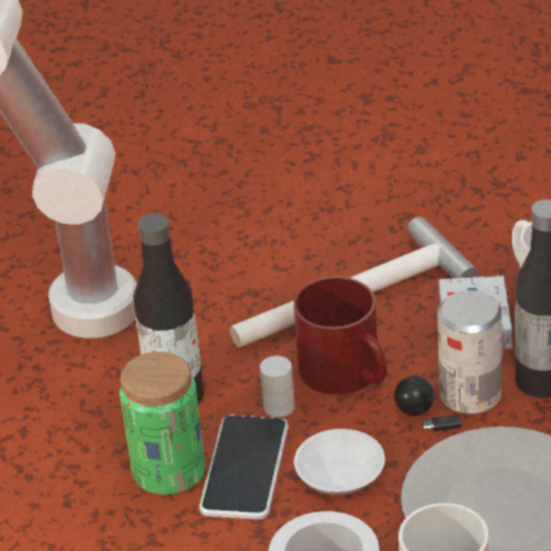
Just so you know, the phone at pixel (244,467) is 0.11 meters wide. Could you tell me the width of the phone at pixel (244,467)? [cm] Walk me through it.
Real size = 11.0 cm (as stated)
Answer: 11.0 cm
